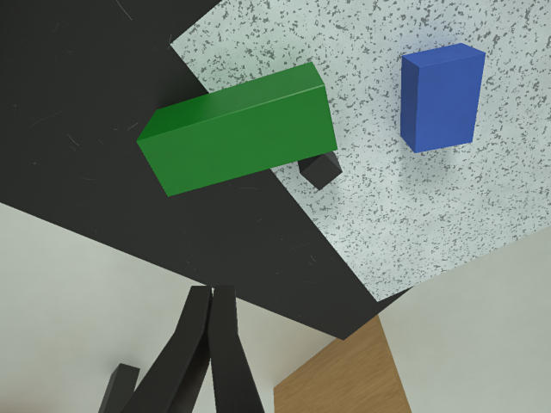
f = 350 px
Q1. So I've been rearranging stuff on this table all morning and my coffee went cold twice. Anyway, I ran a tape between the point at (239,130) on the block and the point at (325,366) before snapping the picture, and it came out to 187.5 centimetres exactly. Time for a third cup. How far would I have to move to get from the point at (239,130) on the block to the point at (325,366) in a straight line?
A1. The stated value is 187.5 centimetres.

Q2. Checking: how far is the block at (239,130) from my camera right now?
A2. That's 27.1 centimetres.

